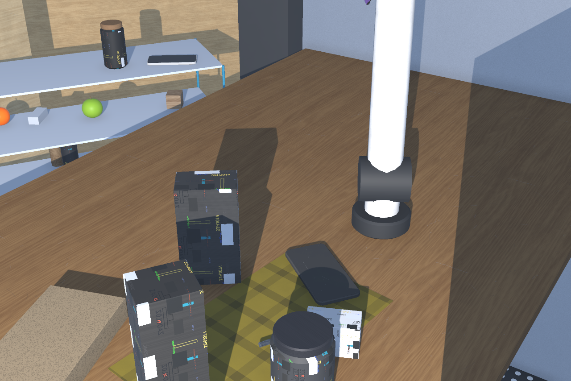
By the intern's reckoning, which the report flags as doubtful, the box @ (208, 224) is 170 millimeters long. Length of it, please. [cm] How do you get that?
Depth ~ 115.7 cm
Opposite edges: (205, 171), (209, 284)
Size in pixels = sqrt((209 - 205)**2 + (284 - 171)**2) = 113 px
Focal length ~ 710 px
Real size = depth * size in pixels / focal length = 115.7 * 113 / 710 = 18.4 cm
